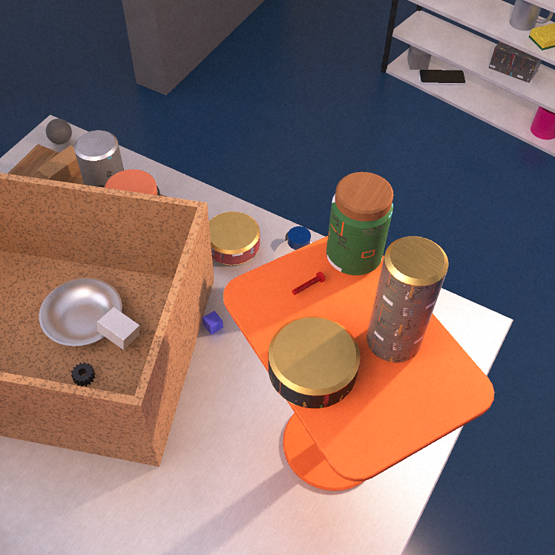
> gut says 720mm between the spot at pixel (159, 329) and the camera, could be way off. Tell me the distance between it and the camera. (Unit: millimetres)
806mm
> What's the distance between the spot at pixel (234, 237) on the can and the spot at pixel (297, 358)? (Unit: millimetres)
447mm
